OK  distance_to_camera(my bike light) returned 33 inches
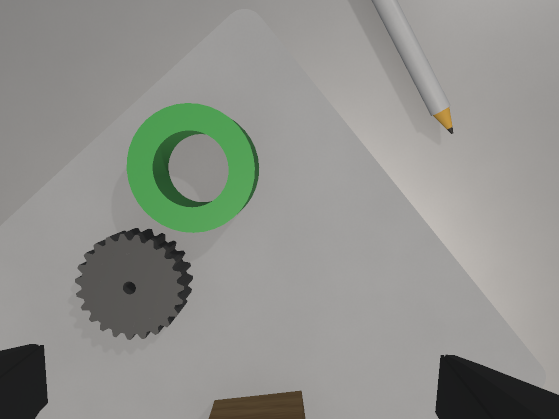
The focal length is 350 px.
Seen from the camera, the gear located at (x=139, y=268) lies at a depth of 6.2 inches.
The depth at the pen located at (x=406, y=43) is 5.8 inches.
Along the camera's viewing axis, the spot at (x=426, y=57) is 6.1 inches out.
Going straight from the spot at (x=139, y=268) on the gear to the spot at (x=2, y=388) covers 3.1 inches.
